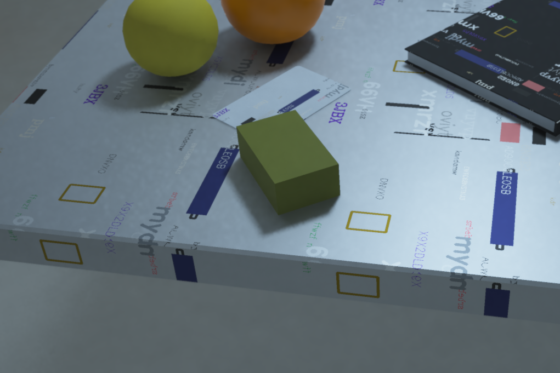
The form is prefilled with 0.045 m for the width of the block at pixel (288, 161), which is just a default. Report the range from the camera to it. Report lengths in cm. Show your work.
Real span ≈ 5.0 cm
Opposite edges: (250, 172), (326, 148)
Span in pixels = √((326 - 250)² + (172 - 148)²) = 80 px
Focal length ≈ 870 px
Depth = focal length · real span / span in pixels = 870 · 5.0 / 80 = 54.4 cm
